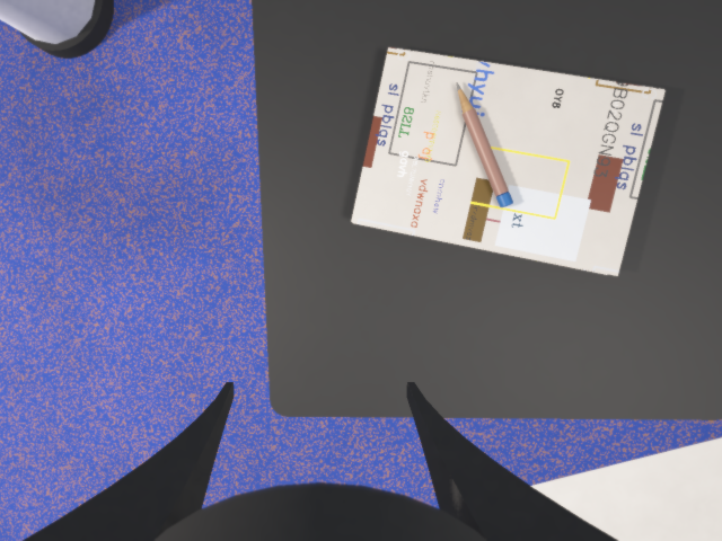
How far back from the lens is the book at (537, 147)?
0.378m

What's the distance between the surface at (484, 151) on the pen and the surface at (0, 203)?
0.443m

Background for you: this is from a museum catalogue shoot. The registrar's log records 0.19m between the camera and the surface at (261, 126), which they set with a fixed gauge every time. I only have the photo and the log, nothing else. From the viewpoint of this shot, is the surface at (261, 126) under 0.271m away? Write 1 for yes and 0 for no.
1

